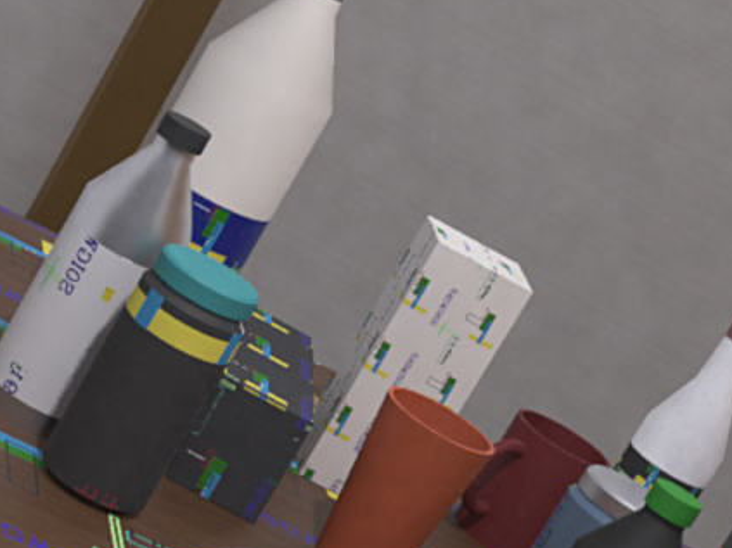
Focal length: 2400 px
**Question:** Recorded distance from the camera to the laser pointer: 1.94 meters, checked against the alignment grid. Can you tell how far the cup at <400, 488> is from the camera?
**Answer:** 1.45 meters from the camera.

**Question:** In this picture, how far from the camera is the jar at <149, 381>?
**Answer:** Around 1.32 meters.

